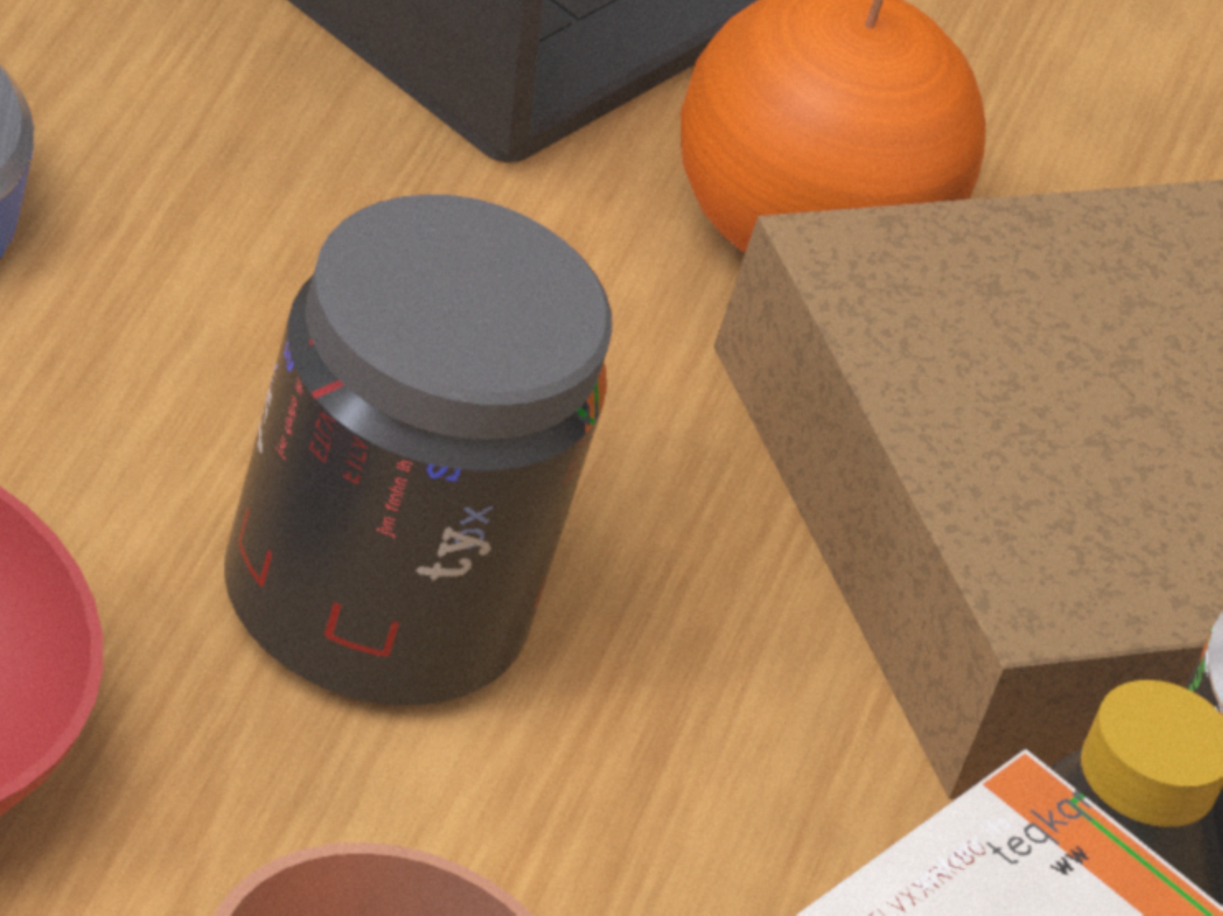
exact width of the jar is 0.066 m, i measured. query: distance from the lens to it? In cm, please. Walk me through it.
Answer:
Real span ≈ 6.6 cm (your figure)
Opposite edges: (266, 405), (573, 493)
Apparent span = sqrt((573 - 266)^2 + (493 - 405)^2) = 319 px
Focal length ≈ 5230 px
Distance = focal length * real span / apparent span = 5230 * 6.6 / 319 = 108.2 cm
